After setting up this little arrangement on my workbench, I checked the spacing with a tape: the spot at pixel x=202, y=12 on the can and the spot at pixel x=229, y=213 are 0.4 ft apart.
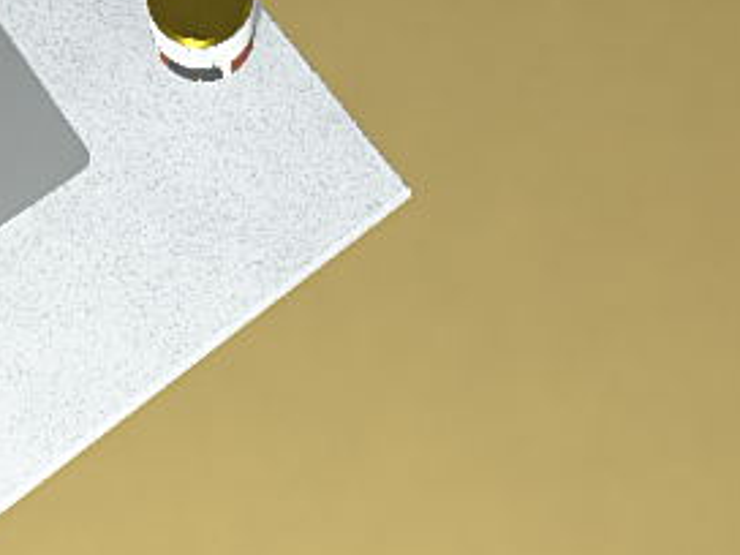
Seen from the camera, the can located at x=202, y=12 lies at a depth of 5.5 ft.
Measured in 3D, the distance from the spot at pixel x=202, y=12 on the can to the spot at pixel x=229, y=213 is 0.4 ft.
